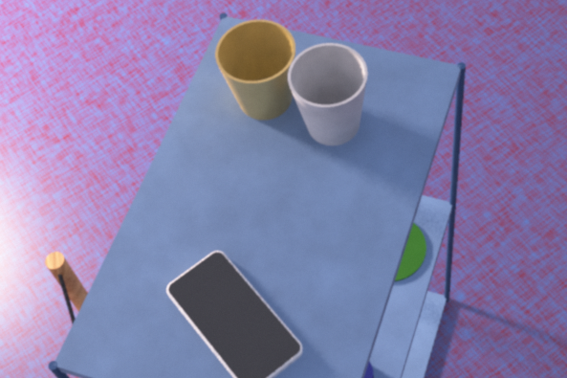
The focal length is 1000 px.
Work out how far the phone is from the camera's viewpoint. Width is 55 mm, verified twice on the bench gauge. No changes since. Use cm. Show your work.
True span = 5.5 cm, as given
Edge pixels: (205, 343), (262, 298)
Apparent span = sqrt((262 - 205)^2 + (343 - 298)^2) = 73 px
Depth = focal length * true span / apparent span = 1000 * 5.5 / 73 = 75.3 cm
